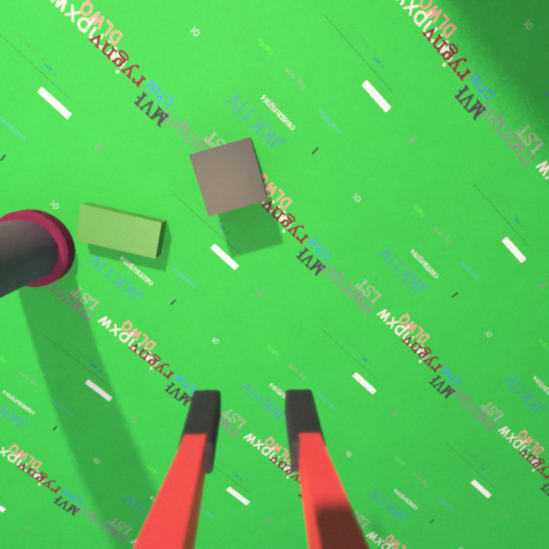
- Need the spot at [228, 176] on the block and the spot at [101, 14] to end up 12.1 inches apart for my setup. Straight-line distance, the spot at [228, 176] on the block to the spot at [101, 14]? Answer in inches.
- 8.7 inches
